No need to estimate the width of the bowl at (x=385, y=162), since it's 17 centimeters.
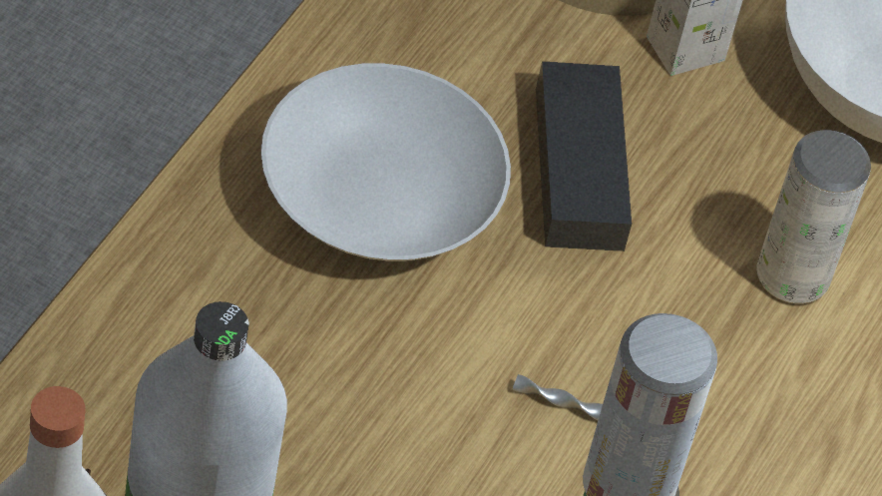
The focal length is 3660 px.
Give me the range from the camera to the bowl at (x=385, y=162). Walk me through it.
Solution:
True size ~ 17.0 cm (as stated)
Opposite edges: (261, 146), (509, 177)
Size in the image = sqrt((509 - 261)**2 + (177 - 146)**2) = 250 px
Distance from the camera = focal length * true size / size in the image = 3660 * 17.0 / 250 = 248.9 cm
